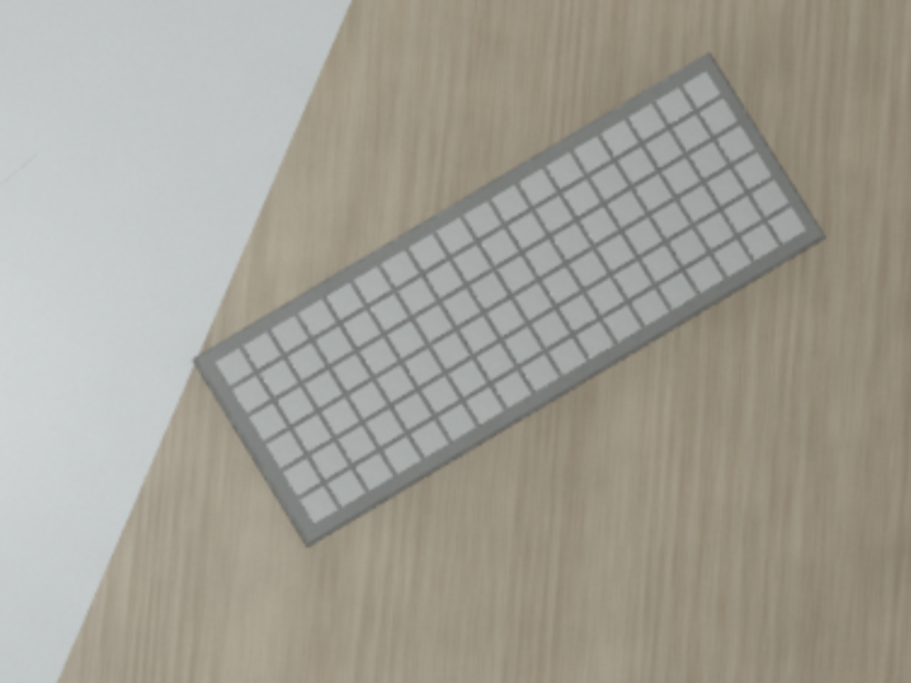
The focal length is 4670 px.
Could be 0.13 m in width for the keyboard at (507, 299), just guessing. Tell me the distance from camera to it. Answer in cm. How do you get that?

True span ≈ 13.0 cm
Edge pixels: (452, 203), (565, 392)
Span in the image = √((565 − 452)² + (392 − 203)²) = 220 px
Distance = focal length × true span / span in the image = 4670 × 13.0 / 220 = 276.0 cm
